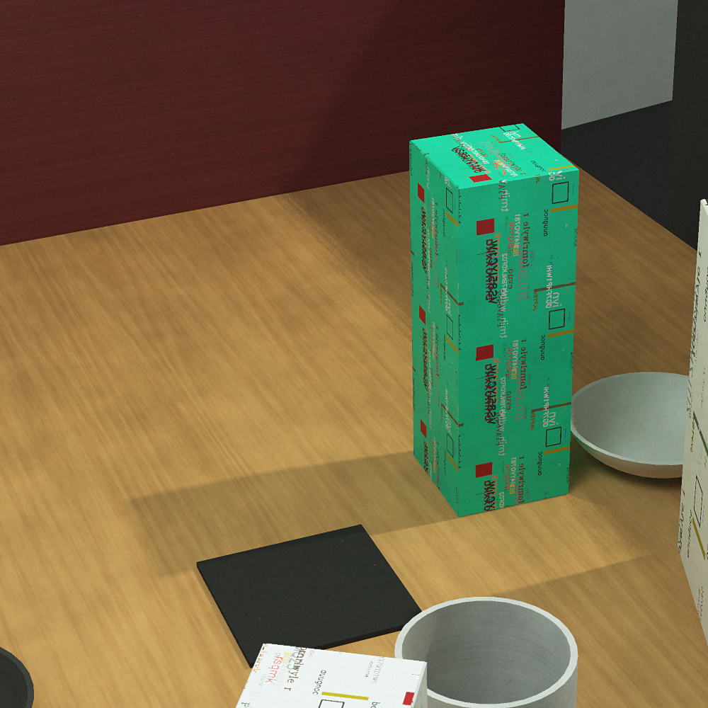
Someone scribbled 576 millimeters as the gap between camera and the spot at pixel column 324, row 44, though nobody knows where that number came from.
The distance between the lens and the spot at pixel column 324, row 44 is 1427 millimeters.
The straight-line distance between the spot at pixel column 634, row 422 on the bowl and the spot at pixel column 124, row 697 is 381 millimeters.
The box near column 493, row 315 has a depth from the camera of 992 millimeters.
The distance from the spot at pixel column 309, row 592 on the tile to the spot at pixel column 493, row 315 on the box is 179 millimeters.
